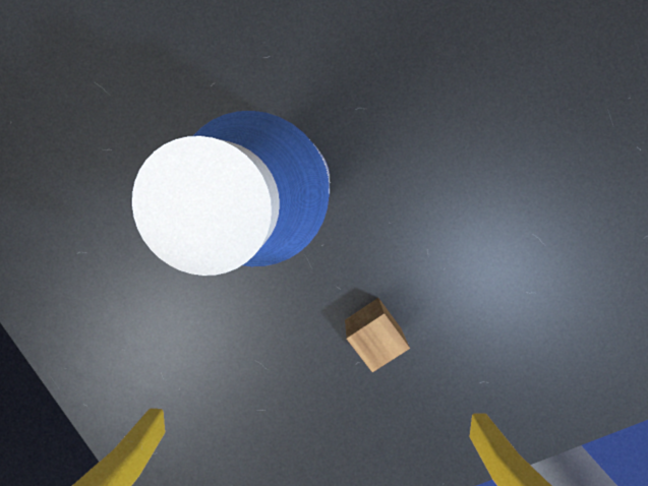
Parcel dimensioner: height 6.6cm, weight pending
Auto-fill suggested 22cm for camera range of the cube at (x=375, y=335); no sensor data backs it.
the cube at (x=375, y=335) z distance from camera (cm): 23.6
